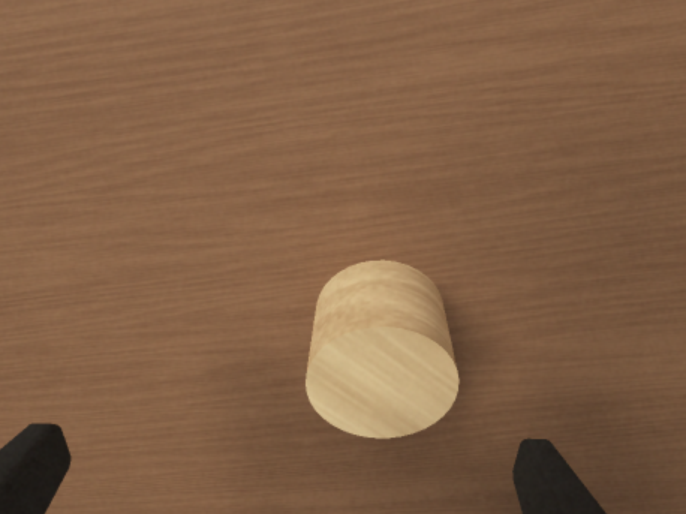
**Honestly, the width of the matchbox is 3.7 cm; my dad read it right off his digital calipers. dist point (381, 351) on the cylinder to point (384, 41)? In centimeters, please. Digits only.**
7

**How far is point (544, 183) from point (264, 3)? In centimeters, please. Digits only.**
7

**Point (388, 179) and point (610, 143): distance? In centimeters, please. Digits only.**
5

